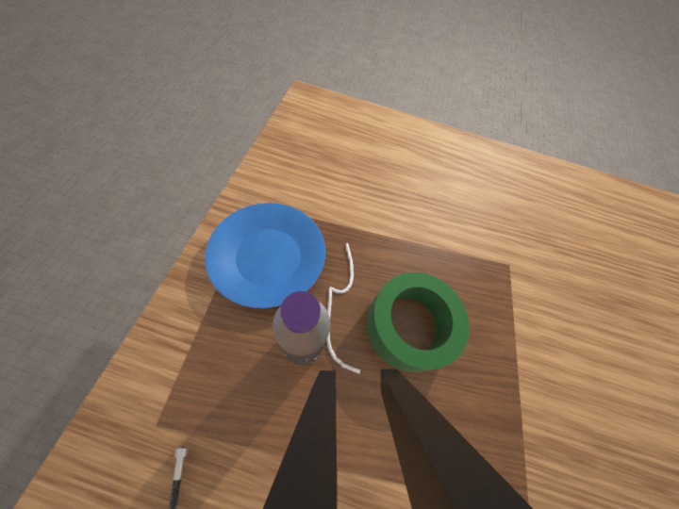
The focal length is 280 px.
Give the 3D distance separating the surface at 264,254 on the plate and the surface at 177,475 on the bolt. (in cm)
about 25.4 cm

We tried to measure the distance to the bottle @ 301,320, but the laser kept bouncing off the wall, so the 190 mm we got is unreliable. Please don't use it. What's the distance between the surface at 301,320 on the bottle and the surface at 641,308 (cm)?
about 53.8 cm

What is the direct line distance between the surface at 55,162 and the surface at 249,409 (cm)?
about 150 cm

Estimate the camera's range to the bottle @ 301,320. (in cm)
about 20.6 cm

